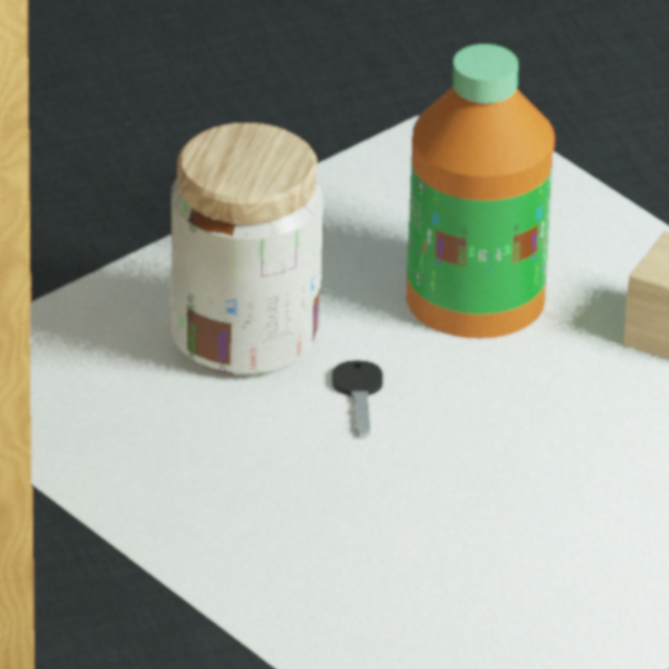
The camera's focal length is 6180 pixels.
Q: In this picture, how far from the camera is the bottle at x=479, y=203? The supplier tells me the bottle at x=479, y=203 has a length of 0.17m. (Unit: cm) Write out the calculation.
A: True size = 17.0 cm (from the question)
Edges: (473, 339), (486, 46)
Apparent size = √((486 − 473)² + (339 − 46)²) = 293 px
Depth = focal length × true size ÷ apparent size = 6180 × 17.0 ÷ 293 = 358.6 cm
